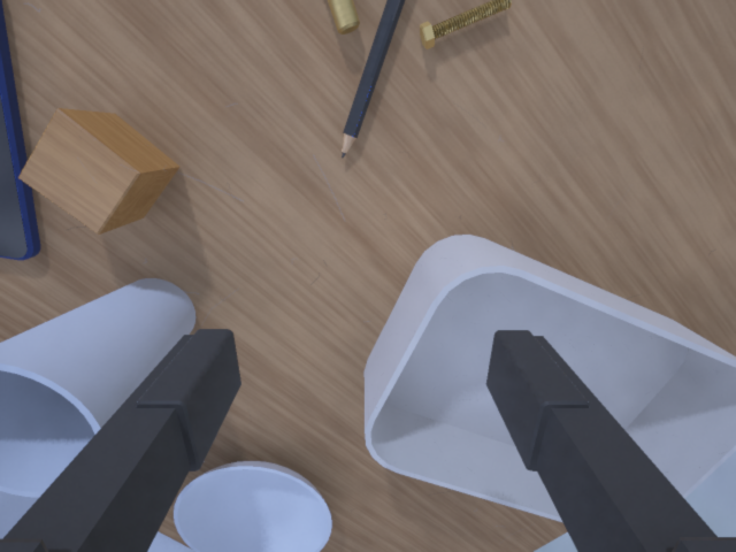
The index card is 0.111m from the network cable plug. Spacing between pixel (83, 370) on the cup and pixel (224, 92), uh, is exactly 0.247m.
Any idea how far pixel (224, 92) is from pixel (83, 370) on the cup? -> 0.247m.
